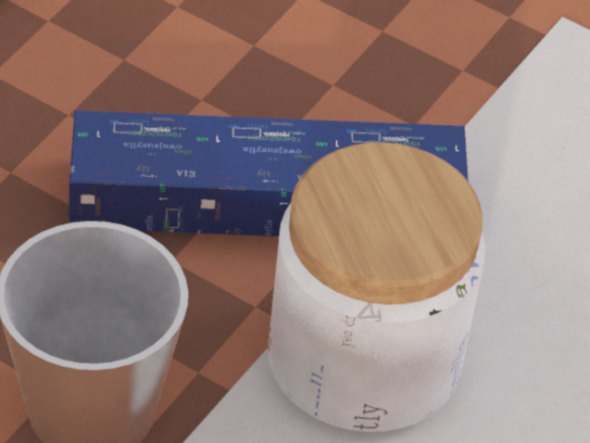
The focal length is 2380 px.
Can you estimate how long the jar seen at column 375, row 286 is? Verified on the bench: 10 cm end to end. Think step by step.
Real span = 10.0 cm (as stated)
Answer: 10.0 cm
